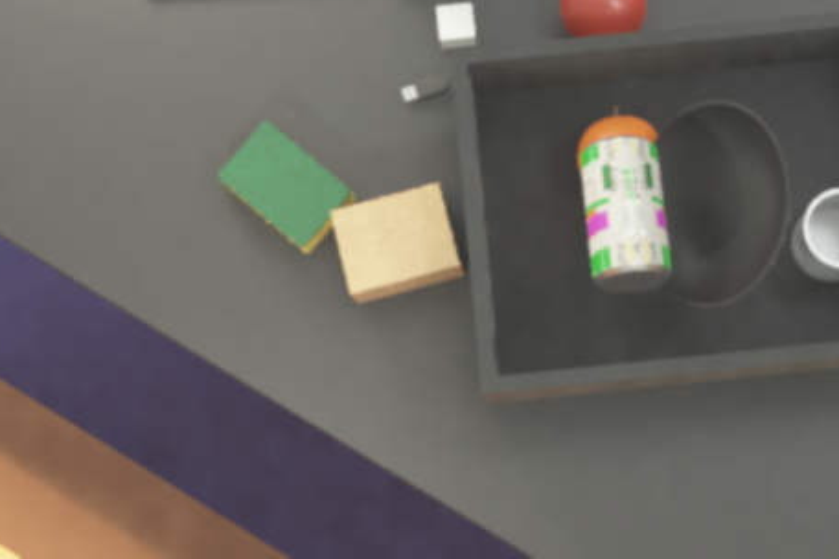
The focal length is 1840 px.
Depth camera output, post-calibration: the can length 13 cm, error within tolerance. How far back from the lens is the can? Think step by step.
Actual span = 13.0 cm (given)
Opposite edges: (617, 136), (634, 291)
Span in pixels = sqrt((634 - 617)^2 + (291 - 136)^2) = 156 px
Distance = focal length * actual span / span in pixels = 1840 * 13.0 / 156 = 153.3 cm
